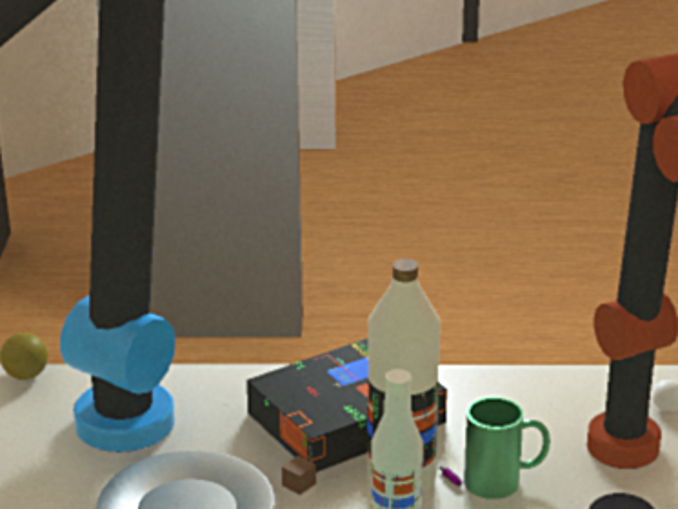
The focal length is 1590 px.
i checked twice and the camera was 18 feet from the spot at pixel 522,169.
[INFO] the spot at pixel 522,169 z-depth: 18 feet
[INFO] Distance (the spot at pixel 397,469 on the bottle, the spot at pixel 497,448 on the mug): 0.7 feet
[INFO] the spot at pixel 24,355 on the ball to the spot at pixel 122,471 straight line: 1.1 feet
